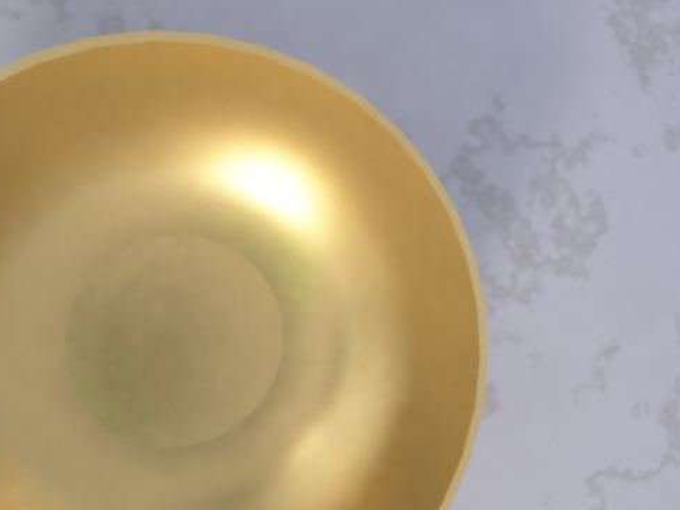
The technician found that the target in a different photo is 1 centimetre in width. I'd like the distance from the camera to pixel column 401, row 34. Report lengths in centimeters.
approximately 29.2 centimeters
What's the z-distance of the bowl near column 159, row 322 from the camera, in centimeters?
approximately 25.8 centimeters
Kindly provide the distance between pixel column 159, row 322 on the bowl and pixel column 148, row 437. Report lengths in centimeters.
approximately 4 centimeters
